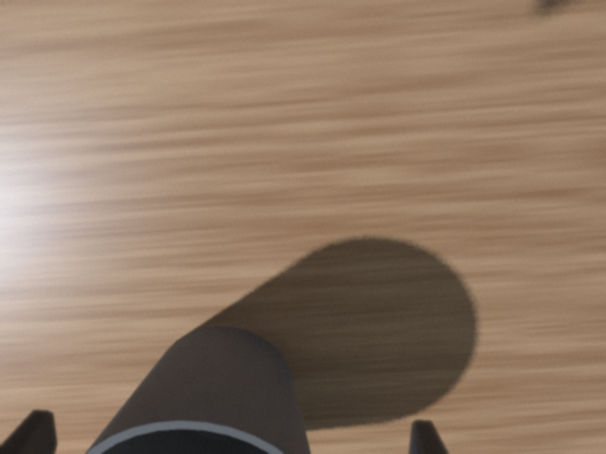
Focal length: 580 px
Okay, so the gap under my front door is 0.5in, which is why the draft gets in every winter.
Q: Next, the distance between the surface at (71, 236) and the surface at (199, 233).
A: 2.1in
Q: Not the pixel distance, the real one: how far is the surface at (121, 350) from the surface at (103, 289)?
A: 1.2in
